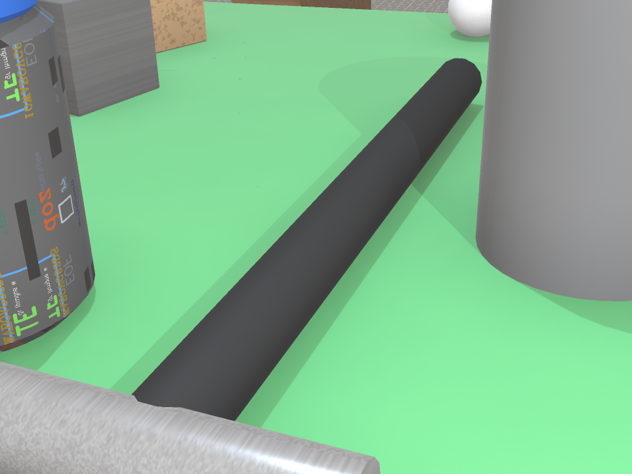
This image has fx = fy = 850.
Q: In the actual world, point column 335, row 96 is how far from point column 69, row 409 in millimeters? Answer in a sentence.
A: Between point column 335, row 96 and point column 69, row 409, the distance is 318 millimetres.
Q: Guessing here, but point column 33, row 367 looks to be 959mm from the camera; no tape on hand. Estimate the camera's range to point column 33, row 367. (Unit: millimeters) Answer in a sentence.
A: Measured from the camera, point column 33, row 367 is 260 millimetres away.
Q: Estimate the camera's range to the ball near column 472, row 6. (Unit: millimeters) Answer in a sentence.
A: Relative to the camera, the ball near column 472, row 6 sits at a depth of 570 millimetres.
